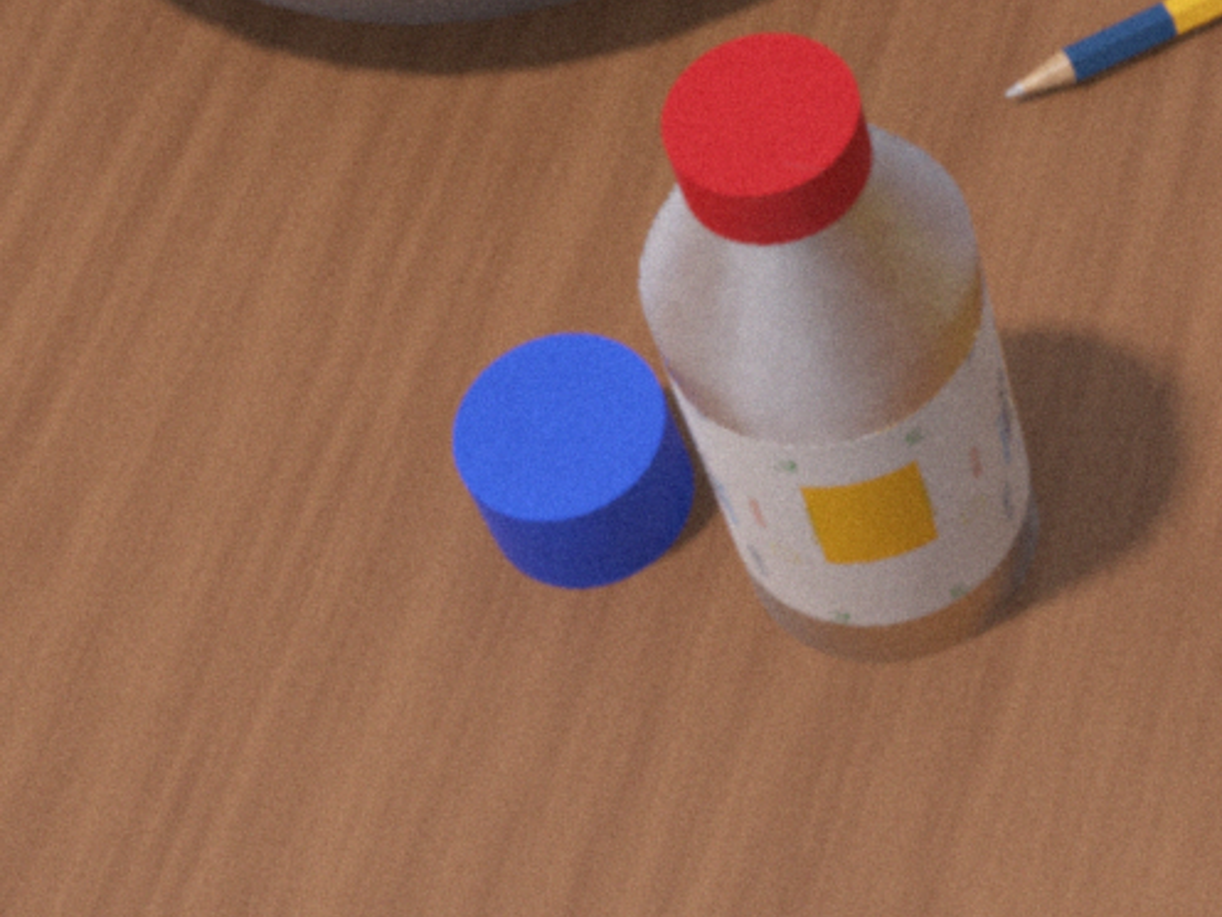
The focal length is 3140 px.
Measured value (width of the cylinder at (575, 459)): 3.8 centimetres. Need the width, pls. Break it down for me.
True size: about 3.8 cm (your figure)
No estimate is needed, so the answer is 3.8 cm.
